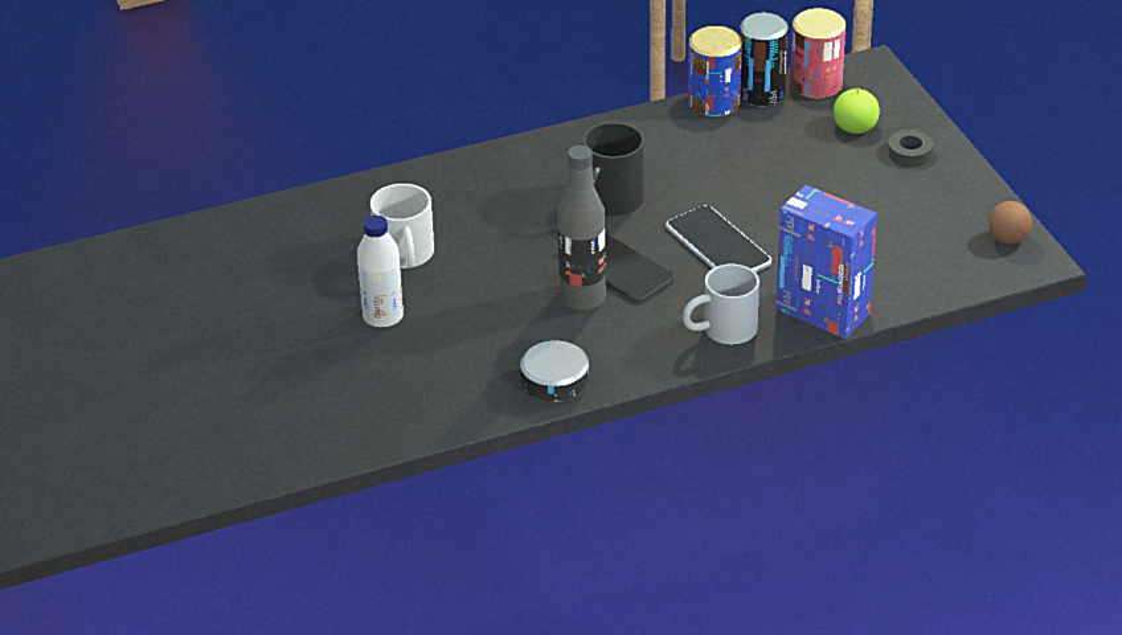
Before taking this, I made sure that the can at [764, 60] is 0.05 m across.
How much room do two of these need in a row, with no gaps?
0.1 m
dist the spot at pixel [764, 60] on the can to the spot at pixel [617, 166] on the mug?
About 0.26 m
